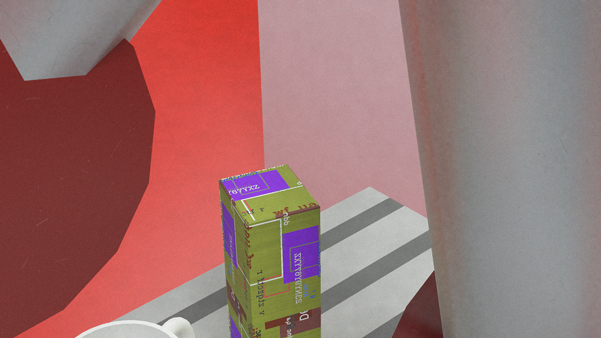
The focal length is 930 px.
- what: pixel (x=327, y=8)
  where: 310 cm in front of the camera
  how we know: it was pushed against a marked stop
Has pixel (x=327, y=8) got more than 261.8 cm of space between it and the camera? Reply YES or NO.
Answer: YES.
